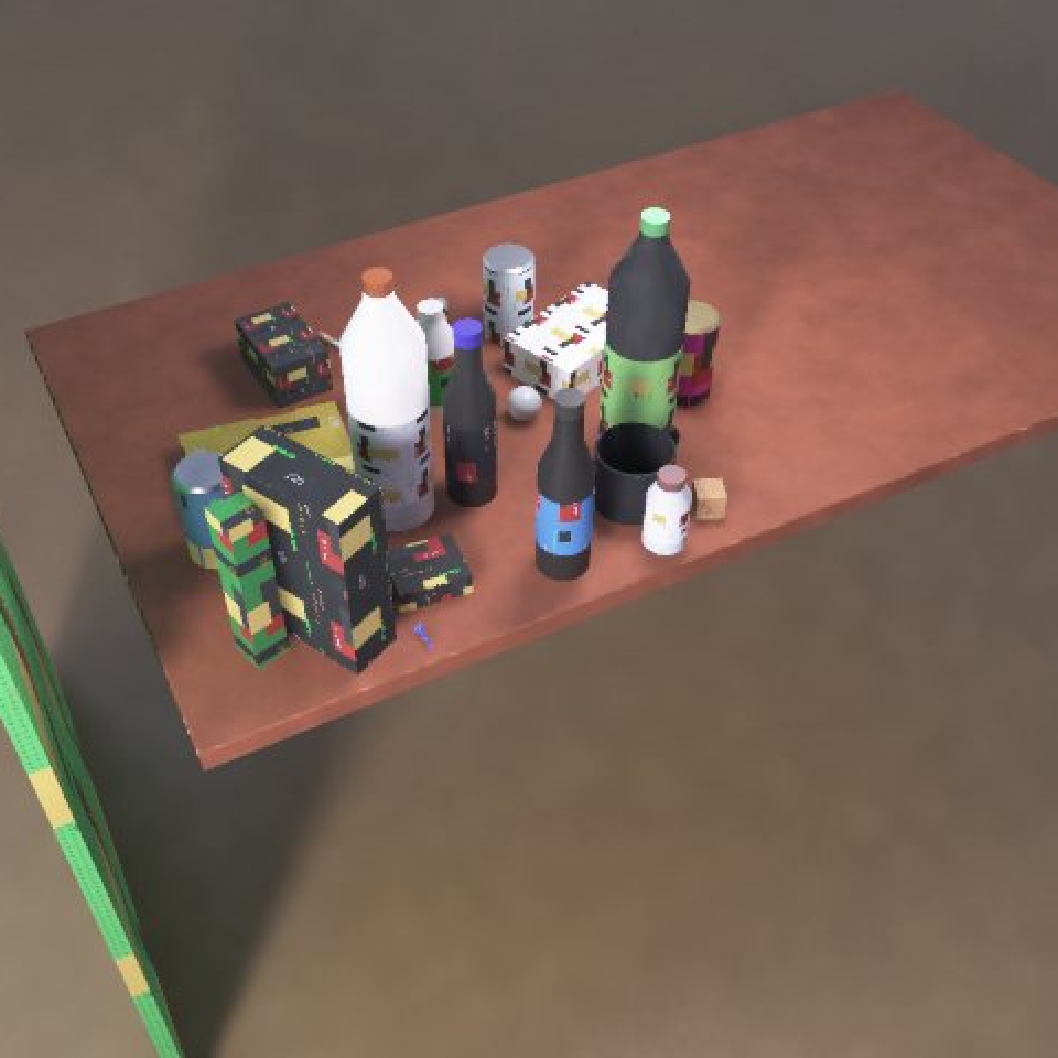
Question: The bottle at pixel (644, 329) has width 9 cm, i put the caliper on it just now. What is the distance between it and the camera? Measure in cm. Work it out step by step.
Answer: Actual span = 9.0 cm (as stated)
Edge pixels: (608, 320), (685, 325)
Span in the image = √((685 − 608)² + (325 − 320)²) = 77 px
Focal length ≈ 1270 px
Depth = focal length × actual span / span in the image = 1270 × 9.0 / 77 = 148.4 cm
